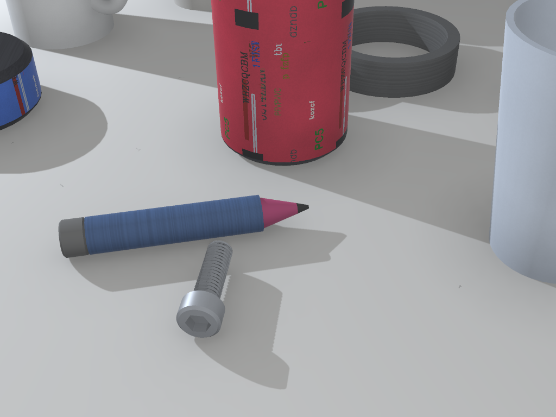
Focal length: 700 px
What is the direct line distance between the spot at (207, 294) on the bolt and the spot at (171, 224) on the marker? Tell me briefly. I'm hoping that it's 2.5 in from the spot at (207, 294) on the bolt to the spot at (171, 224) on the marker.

About 2.1 in.

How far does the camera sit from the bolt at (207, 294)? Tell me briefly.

Around 11.2 in.

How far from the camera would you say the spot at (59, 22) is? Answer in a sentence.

Its depth is about 19.7 in.

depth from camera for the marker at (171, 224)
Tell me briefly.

About 12.8 in from the camera.

